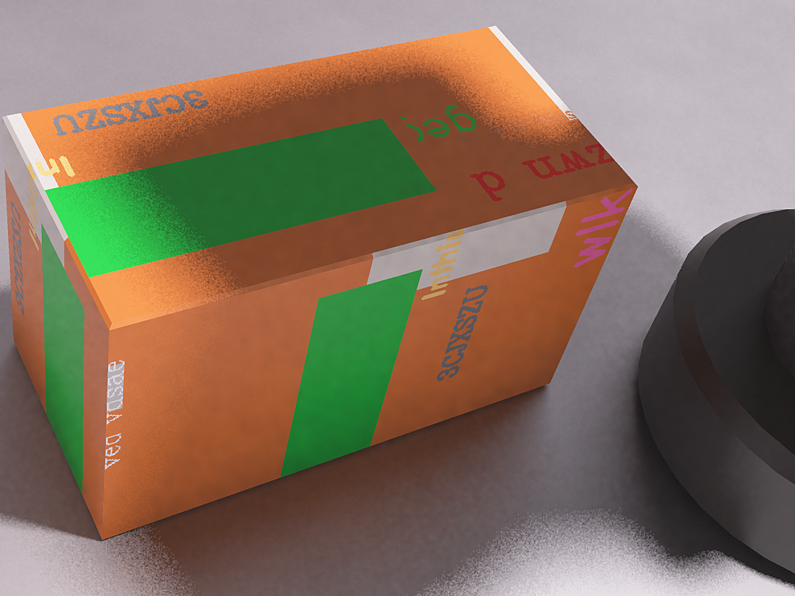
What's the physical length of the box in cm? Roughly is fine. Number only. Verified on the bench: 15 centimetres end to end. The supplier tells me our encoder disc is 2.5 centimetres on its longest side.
15
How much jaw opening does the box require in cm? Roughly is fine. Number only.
10
